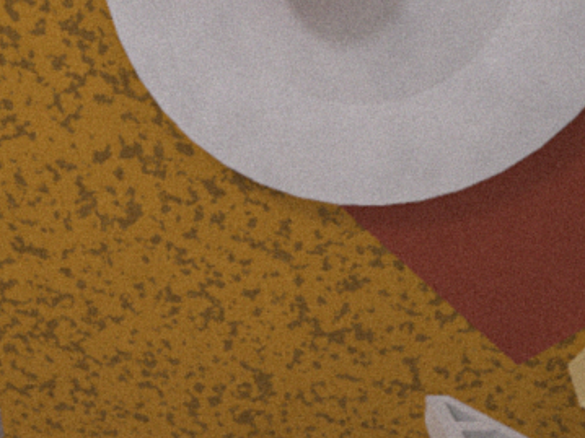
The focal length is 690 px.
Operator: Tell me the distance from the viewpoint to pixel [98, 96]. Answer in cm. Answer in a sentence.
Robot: Its depth is about 34.5 centimeters.
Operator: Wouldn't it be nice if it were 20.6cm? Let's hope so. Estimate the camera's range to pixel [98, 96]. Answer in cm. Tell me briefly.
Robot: 34.5 centimeters, roughly.
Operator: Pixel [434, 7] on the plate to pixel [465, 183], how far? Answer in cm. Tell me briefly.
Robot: Around 8.3 centimeters, point to point.
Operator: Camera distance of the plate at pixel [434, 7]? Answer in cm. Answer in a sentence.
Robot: It's roughly 29.6 centimeters from the lens.
